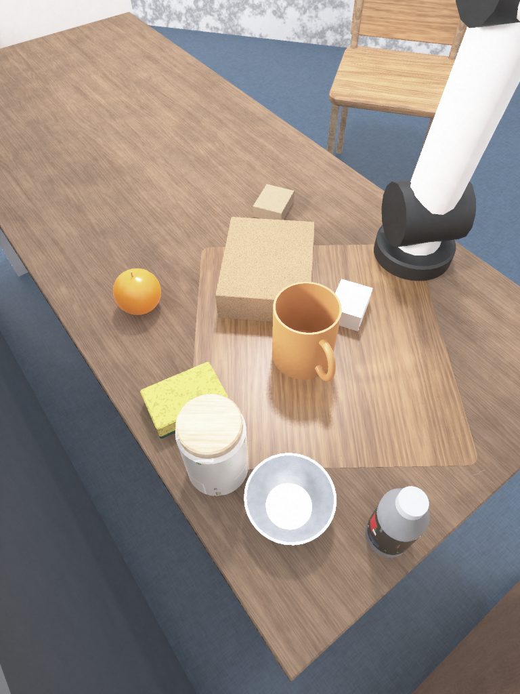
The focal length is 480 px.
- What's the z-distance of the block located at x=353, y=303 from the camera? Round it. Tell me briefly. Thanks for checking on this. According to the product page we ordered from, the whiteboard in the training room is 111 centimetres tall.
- That's 75 centimetres.
